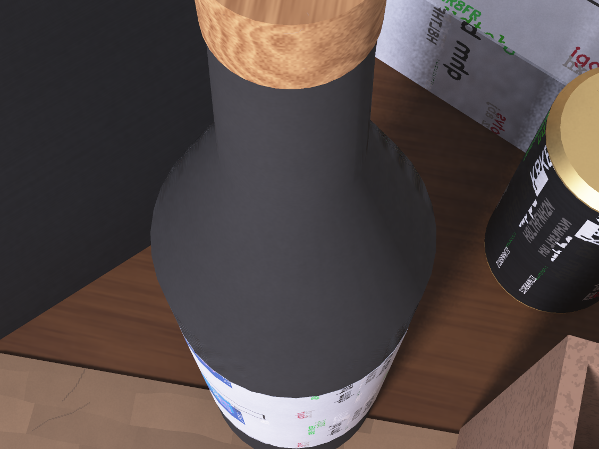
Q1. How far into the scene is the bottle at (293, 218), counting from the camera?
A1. 179 mm

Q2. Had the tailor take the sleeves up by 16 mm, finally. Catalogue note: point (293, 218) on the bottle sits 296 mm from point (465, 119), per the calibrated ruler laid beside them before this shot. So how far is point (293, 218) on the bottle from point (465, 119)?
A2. 296 mm

